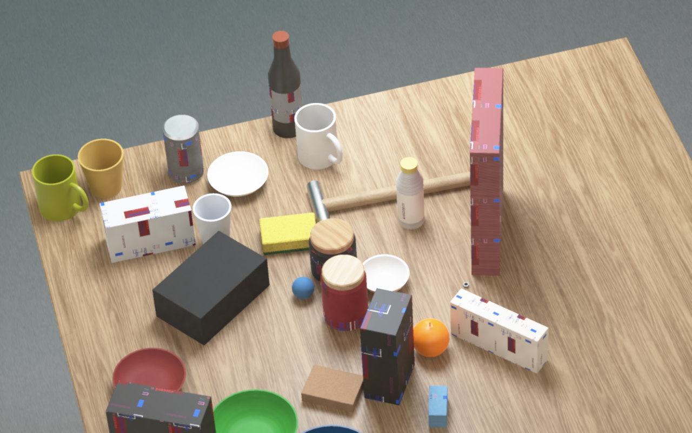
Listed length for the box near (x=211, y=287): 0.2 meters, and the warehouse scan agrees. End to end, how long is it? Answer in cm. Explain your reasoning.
Physical span ≈ 20.0 cm (your figure)
So the length is 20.0 cm.
